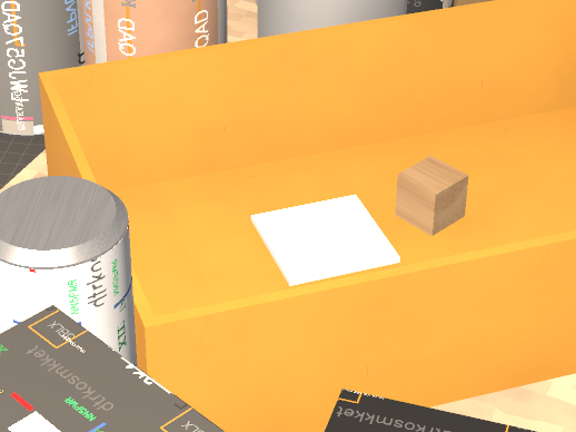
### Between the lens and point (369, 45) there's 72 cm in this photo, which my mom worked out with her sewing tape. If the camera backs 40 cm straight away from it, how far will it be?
That would be 112 cm.

